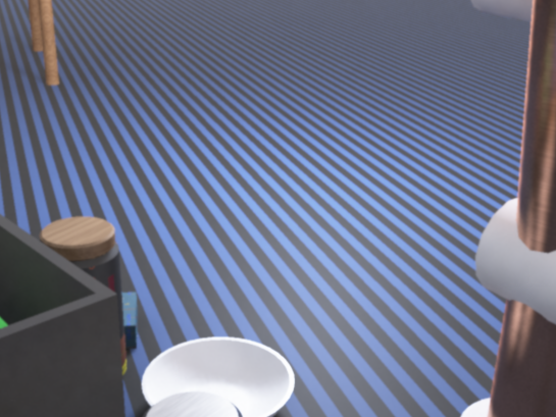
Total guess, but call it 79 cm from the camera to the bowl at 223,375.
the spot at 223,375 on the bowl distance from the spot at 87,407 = 19.7 cm
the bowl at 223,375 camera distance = 71.6 cm
